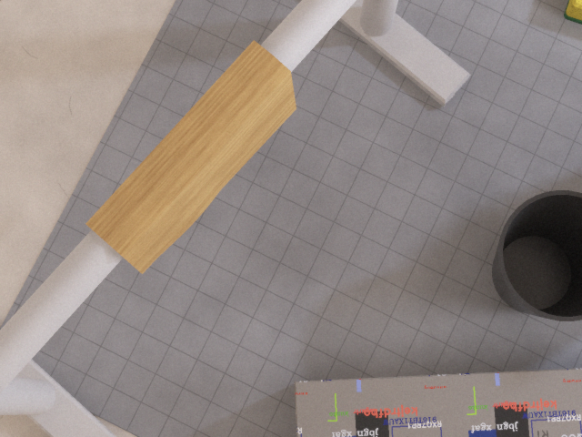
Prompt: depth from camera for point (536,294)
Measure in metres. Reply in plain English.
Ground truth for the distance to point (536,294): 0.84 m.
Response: The distance from the camera to point (536,294) is 0.84 m.

